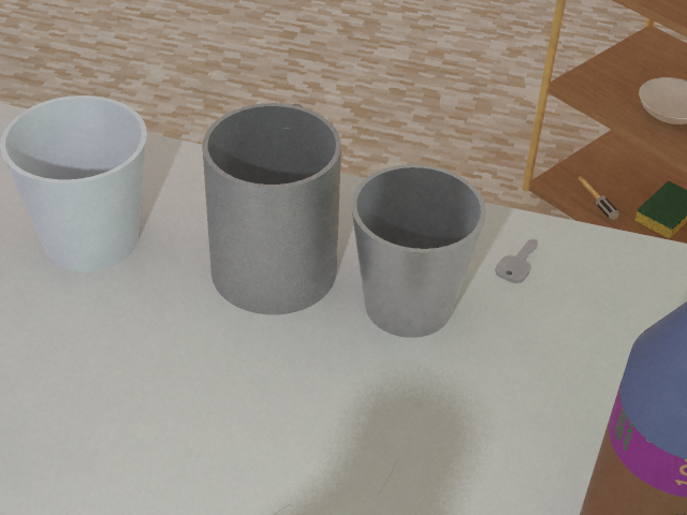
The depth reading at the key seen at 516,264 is 70.5 centimetres.
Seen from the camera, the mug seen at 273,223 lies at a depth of 62 centimetres.
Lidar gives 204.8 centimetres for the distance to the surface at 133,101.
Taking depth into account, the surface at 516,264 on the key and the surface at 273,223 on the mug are 17.3 centimetres apart.
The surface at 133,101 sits 204.8 centimetres from the camera.
